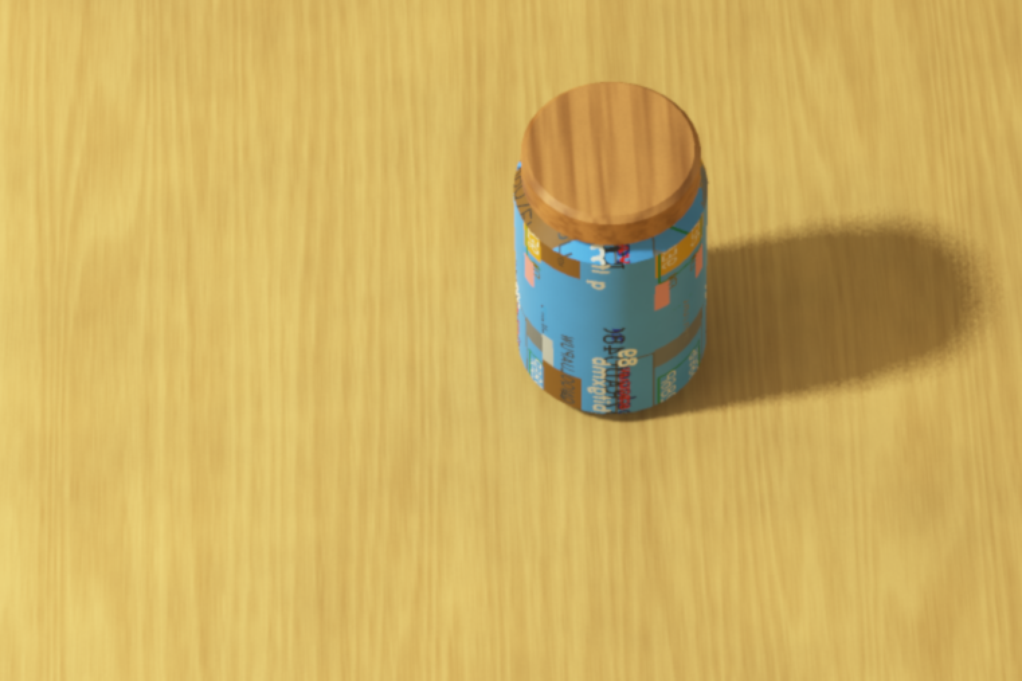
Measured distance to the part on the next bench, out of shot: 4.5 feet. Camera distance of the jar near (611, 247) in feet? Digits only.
5.8
